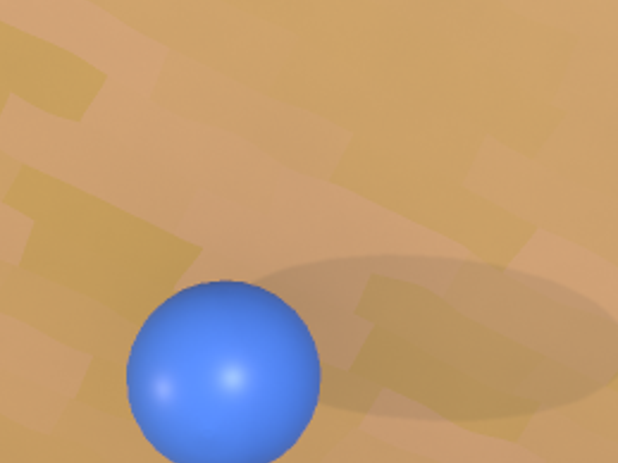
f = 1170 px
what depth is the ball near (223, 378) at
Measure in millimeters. 238
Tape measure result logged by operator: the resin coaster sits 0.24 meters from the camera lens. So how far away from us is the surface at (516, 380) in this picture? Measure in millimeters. 278
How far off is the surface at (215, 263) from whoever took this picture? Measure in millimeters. 272
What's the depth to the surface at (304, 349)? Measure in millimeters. 249
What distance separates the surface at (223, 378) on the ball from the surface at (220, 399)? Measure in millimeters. 4
